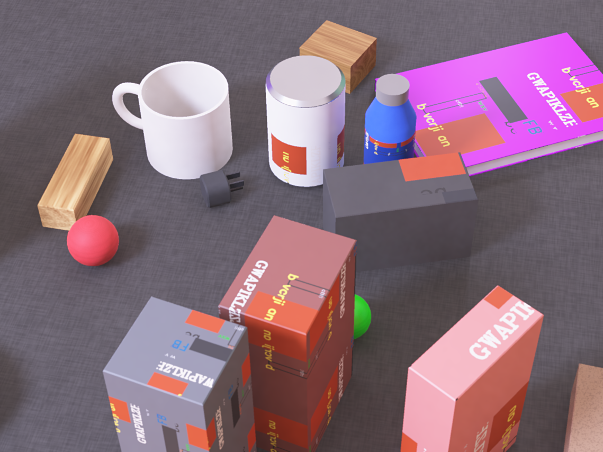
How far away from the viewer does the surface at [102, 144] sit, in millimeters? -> 1111
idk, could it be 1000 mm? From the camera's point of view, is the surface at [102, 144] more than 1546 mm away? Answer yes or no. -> No.
